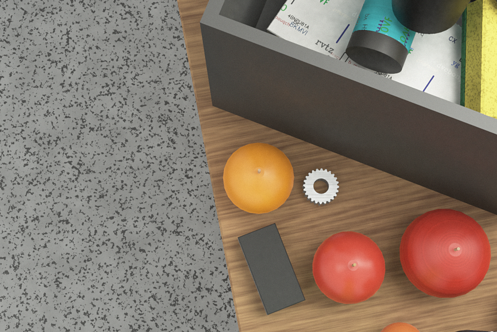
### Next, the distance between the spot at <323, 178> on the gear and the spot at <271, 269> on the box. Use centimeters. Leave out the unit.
10

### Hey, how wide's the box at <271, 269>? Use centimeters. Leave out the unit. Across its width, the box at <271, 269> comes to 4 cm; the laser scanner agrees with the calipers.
4

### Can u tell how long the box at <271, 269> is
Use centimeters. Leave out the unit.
8

